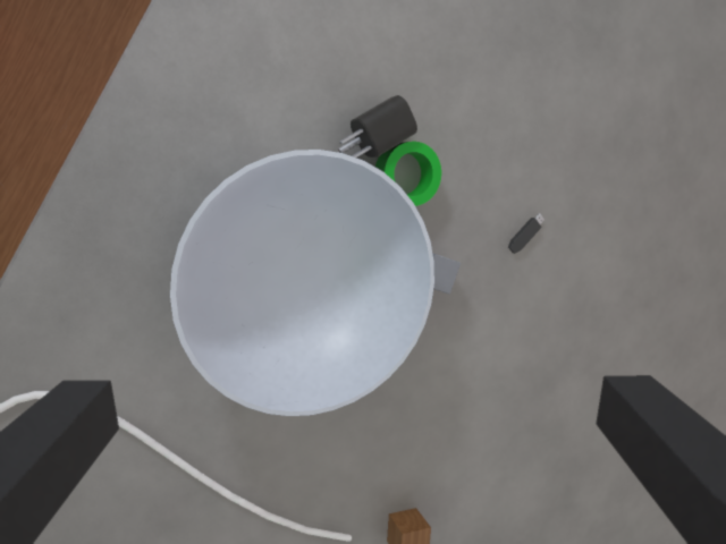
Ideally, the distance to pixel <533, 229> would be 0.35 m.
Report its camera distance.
approximately 0.436 m
